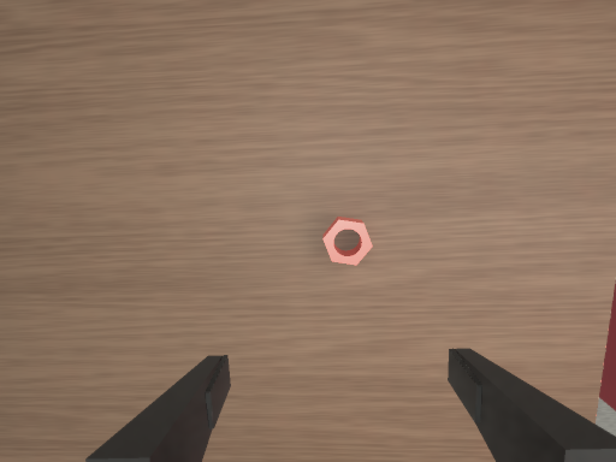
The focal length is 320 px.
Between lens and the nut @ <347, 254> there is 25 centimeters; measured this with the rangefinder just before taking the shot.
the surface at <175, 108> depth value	25 centimeters
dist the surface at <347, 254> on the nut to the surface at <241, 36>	18 centimeters
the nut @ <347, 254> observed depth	25 centimeters
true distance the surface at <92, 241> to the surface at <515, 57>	36 centimeters
